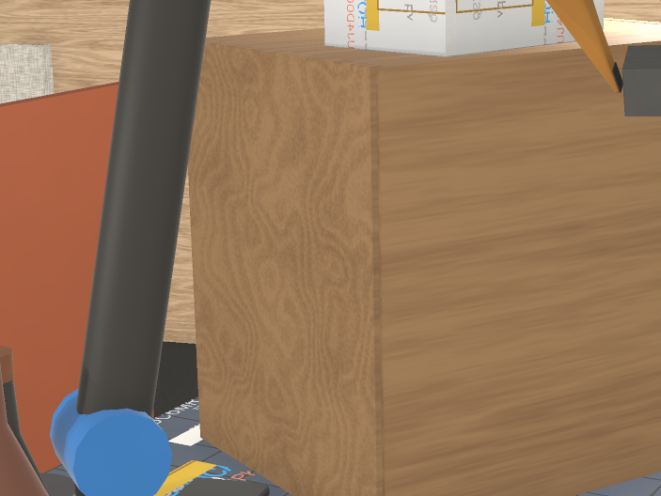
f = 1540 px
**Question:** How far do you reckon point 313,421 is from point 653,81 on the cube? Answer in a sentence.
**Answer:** From point 653,81 on the cube to point 313,421 it is 16 inches.

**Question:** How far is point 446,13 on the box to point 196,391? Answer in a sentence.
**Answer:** A straight line from point 446,13 on the box to point 196,391 would be 99.2 inches long.

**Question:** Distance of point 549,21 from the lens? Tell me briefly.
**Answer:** The depth of point 549,21 is 48.9 inches.

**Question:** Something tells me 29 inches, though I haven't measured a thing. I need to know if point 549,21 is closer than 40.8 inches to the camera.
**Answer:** no

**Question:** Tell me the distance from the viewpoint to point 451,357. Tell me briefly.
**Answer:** Point 451,357 is at a depth of 47.4 inches.

